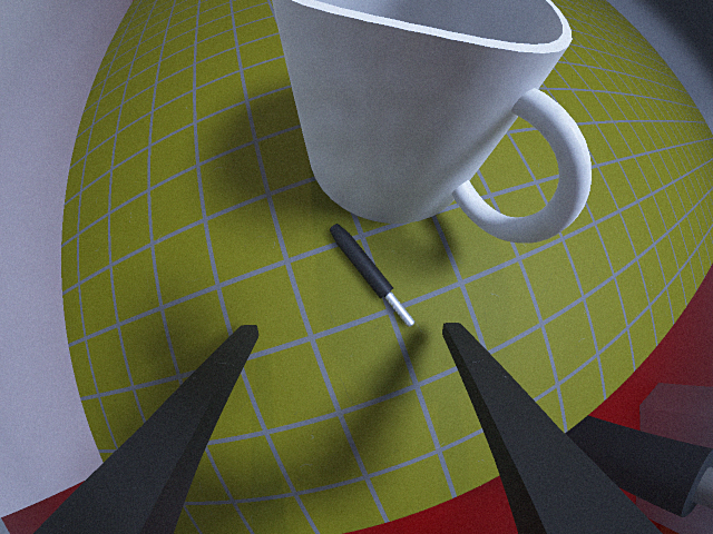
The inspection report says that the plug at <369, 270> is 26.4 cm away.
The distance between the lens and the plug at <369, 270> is 26.4 cm.
